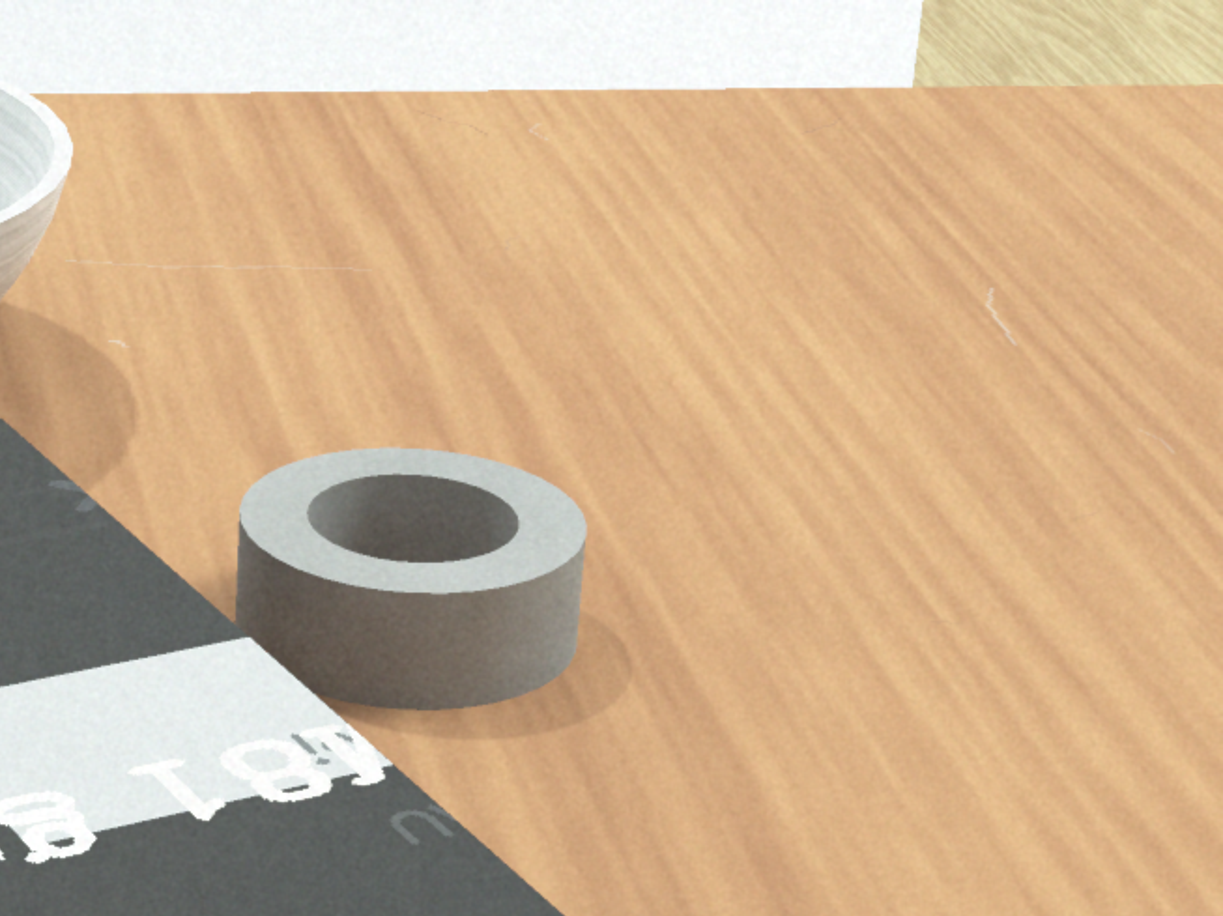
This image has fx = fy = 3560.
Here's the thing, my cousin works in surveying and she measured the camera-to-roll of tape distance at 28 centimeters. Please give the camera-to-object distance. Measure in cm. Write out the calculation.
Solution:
Depth: about 28.0 cm (from the question)
Answer: 28.0 cm
